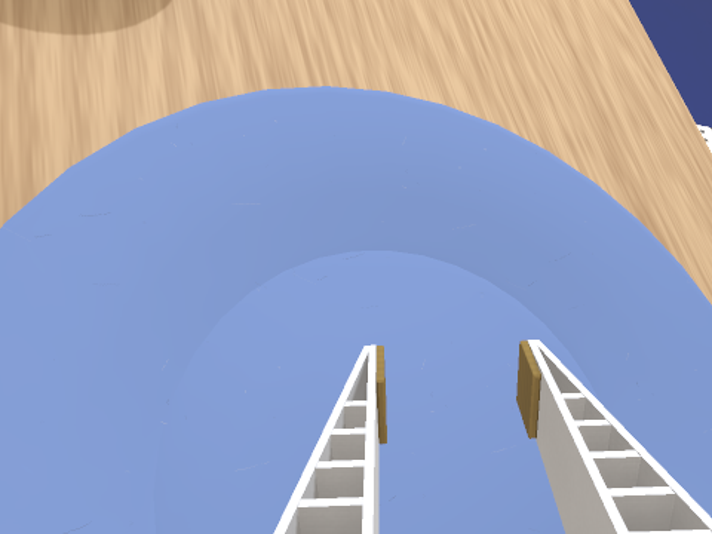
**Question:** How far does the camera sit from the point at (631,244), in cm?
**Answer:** 23 cm

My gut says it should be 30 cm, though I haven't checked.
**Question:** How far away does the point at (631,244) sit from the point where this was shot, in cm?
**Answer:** 23 cm

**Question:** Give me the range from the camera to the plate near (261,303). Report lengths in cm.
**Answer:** 19 cm

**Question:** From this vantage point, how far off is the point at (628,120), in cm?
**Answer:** 29.8 cm

